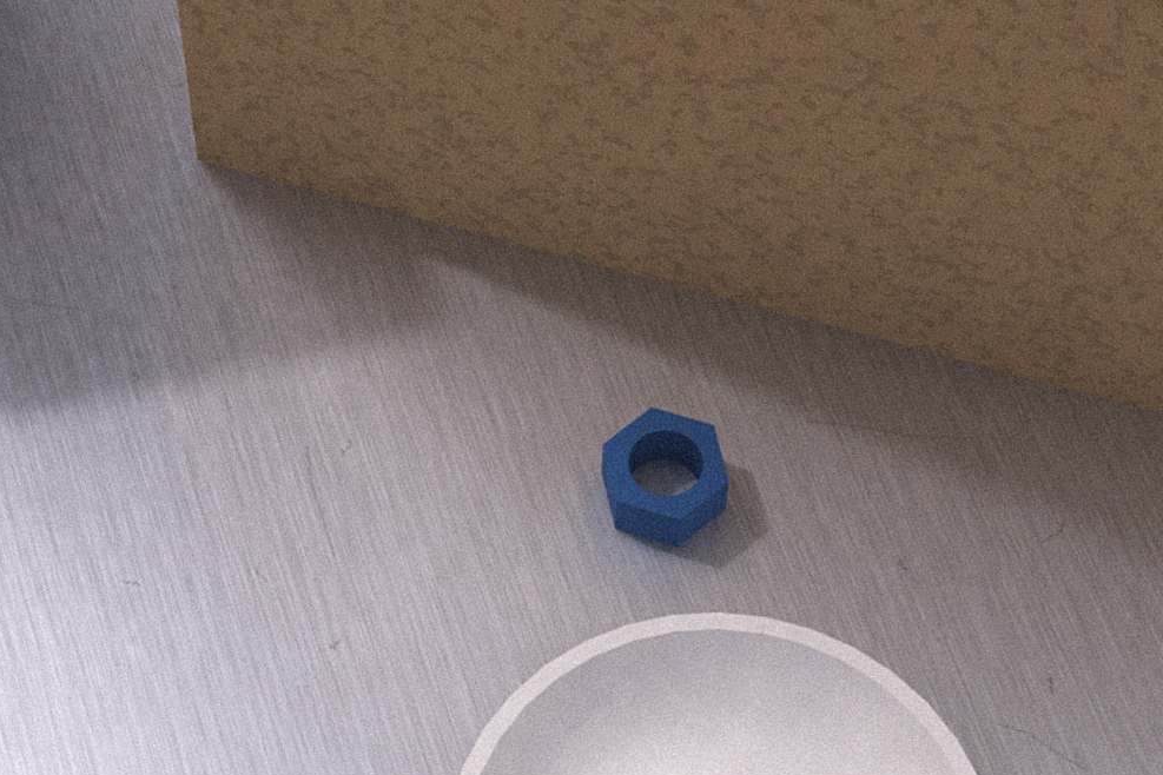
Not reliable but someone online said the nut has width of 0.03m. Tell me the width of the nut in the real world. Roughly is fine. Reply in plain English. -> The nut: about 0.02m.
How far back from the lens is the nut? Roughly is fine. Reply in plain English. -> 0.6m from the camera.
